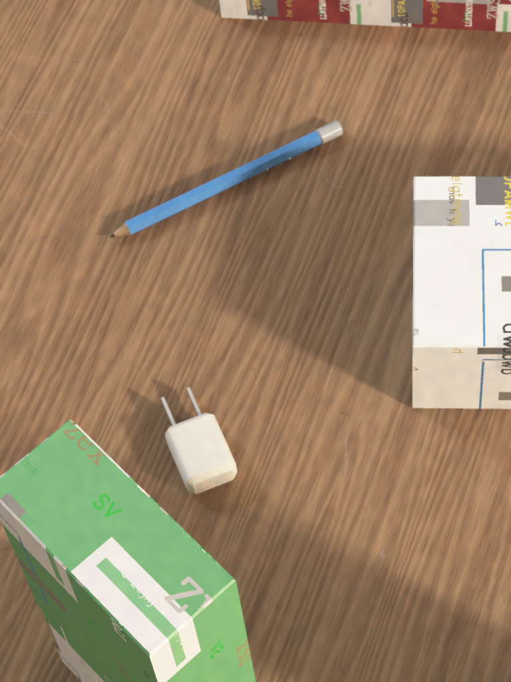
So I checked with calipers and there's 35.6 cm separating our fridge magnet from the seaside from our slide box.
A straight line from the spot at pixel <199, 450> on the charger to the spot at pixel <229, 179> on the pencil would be 15.4 cm long.
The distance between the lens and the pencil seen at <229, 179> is 93.8 cm.
